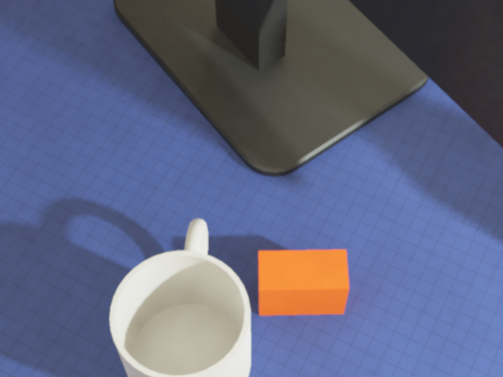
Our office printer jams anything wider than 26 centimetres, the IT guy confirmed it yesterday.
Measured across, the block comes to 5.6 centimetres.
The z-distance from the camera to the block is 55.6 centimetres.
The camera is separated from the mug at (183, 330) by 57.9 centimetres.
